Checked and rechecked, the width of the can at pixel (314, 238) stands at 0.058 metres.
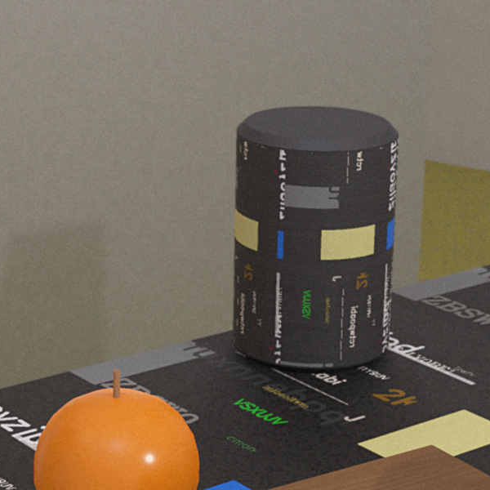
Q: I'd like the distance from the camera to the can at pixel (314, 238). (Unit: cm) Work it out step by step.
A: Real size = 5.8 cm, as given
Endpoints: (235, 238), (393, 241)
Size in the image = sqrt((393 - 235)^2 + (241 - 238)^2) = 158 px
Focal length ≈ 1760 px
Depth = focal length * real size / size in the image = 1760 * 5.8 / 158 = 64.6 cm
